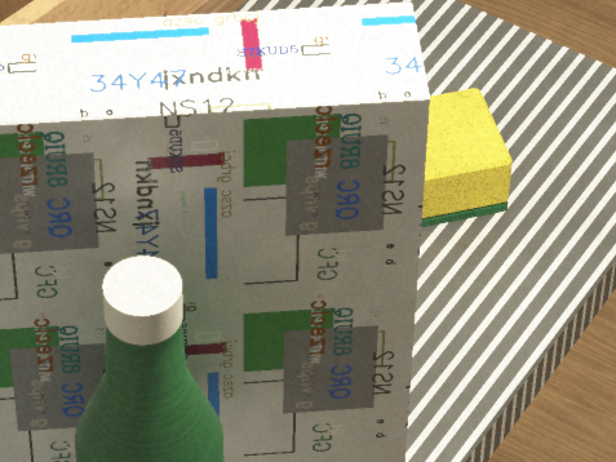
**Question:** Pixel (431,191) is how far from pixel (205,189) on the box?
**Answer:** About 31.5 centimeters.

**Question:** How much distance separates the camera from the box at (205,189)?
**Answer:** About 102.6 centimeters.

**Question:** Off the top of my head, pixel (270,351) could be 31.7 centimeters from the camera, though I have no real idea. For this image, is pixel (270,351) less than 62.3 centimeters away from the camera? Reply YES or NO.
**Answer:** NO.

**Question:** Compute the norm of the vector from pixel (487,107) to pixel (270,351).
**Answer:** About 29.3 centimeters.

